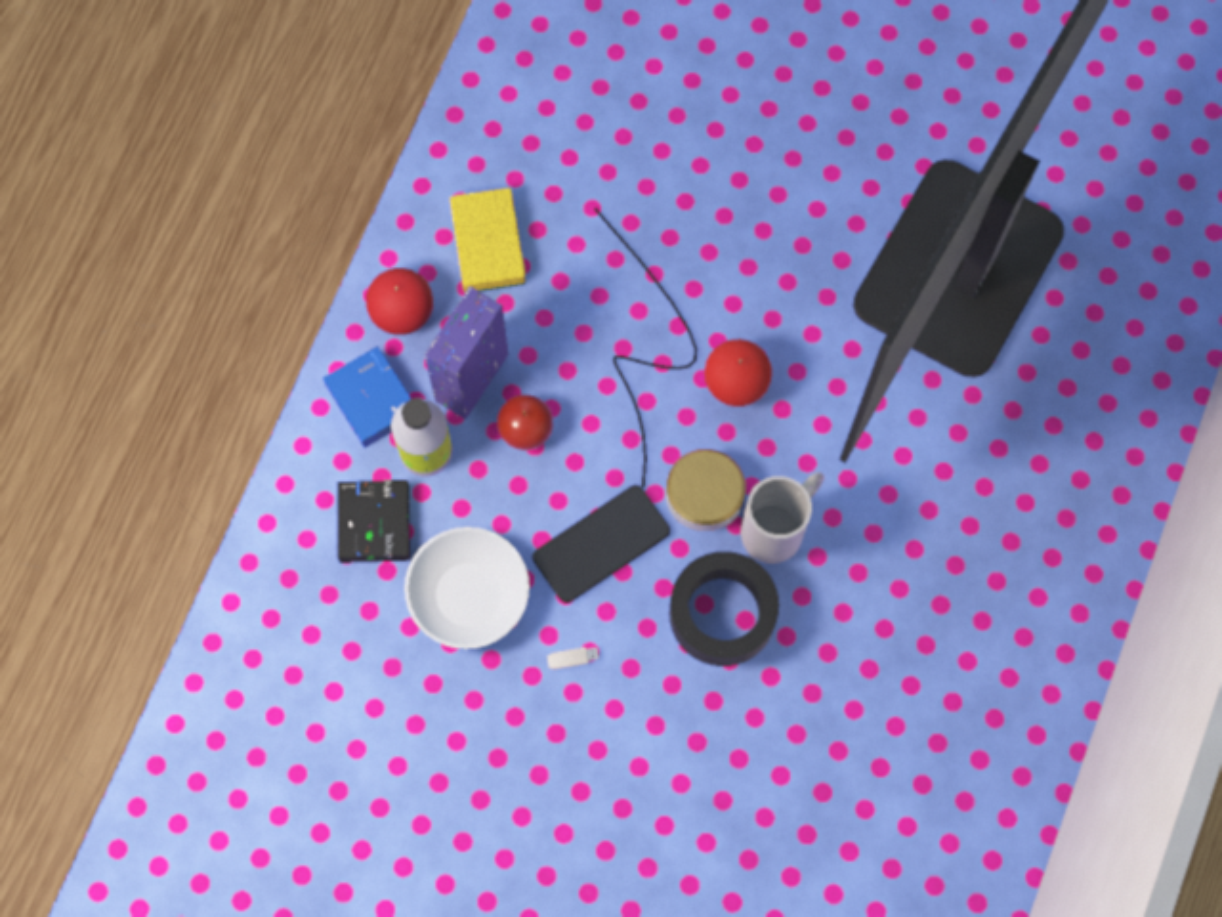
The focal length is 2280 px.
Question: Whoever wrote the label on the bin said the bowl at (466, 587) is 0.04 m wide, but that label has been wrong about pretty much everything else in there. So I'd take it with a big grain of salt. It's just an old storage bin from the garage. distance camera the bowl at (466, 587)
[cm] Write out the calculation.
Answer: True span ≈ 12.7 cm
Edge pixels: (423, 630), (508, 545)
Span in the image = √((508 − 423)² + (630 − 545)²) = 120 px
Depth = focal length × true span / span in the image = 2280 × 12.7 / 120 = 241.3 cm
